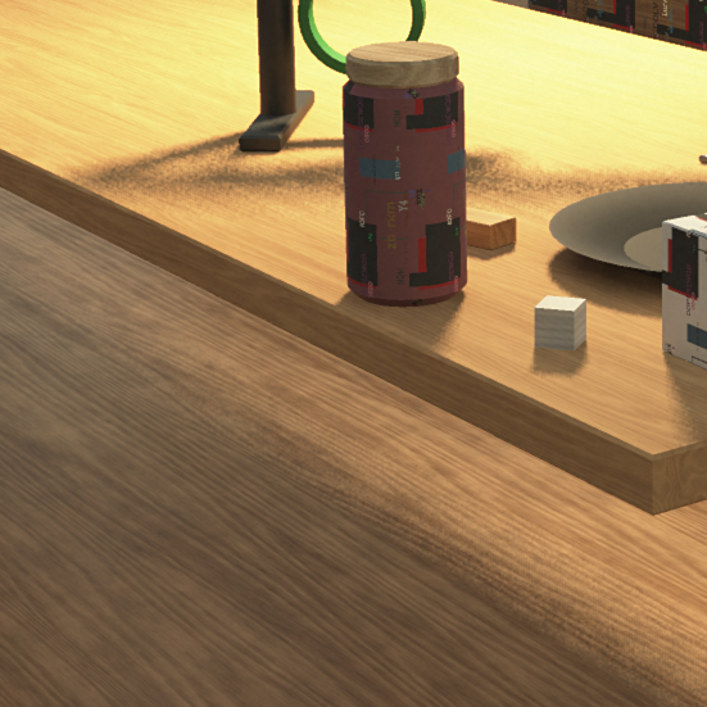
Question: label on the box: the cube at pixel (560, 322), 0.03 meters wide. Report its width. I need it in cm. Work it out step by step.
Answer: Actual span = 3.0 cm (your figure)
So the width is 3.0 cm.
